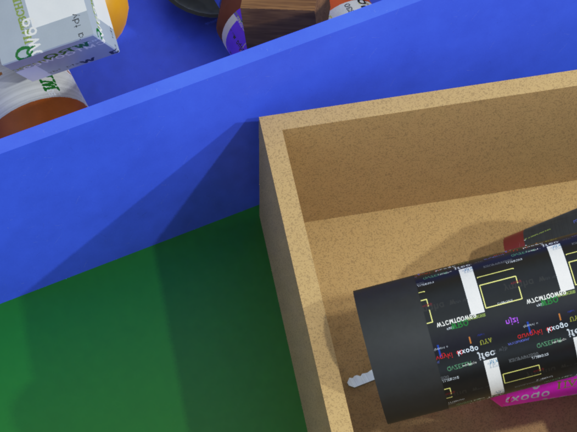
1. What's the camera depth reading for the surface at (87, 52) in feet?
approximately 5 ft
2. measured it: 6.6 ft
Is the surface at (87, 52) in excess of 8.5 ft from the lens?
no
